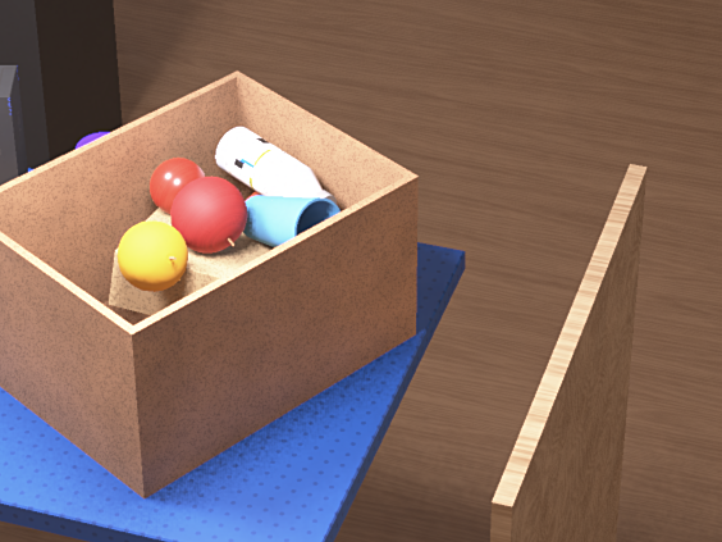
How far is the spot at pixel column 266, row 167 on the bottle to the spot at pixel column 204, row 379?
About 0.31 m
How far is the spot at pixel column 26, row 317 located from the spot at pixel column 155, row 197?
About 0.23 m
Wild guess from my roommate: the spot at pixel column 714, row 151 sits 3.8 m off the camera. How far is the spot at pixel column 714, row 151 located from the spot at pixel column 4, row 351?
About 1.86 m
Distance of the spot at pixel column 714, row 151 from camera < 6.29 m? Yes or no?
Yes
